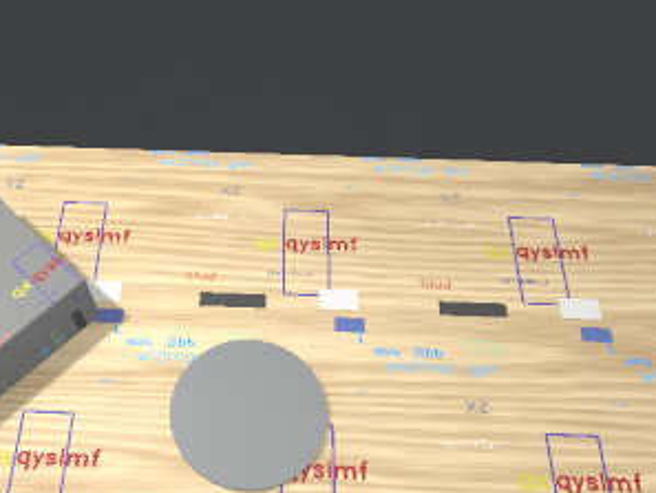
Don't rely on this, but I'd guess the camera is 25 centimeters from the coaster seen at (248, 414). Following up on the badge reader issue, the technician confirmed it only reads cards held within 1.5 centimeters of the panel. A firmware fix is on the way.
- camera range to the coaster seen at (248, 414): 33 centimeters
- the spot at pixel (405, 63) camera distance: 163 centimeters
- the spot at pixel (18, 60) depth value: 148 centimeters
